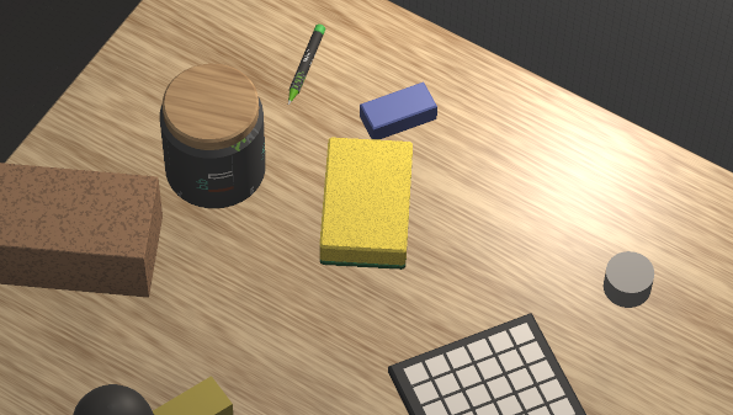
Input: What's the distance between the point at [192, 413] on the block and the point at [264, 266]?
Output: Approx. 0.16 m.
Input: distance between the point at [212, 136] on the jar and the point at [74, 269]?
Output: Approx. 0.16 m.
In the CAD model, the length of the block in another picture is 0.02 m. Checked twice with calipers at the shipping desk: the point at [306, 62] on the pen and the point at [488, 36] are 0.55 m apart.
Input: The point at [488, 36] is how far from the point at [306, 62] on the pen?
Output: 0.55 m.
